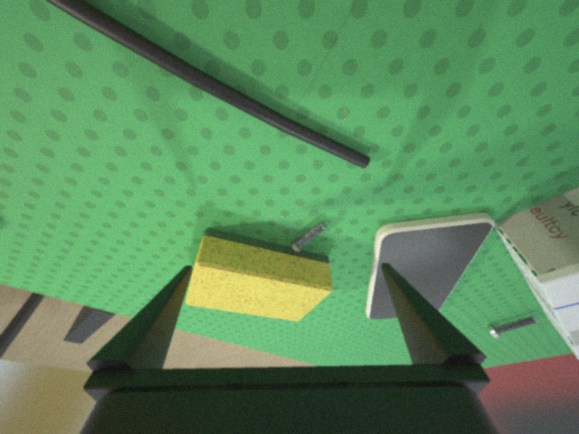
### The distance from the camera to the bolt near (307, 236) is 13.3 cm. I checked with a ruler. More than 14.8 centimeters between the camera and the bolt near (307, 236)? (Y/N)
N

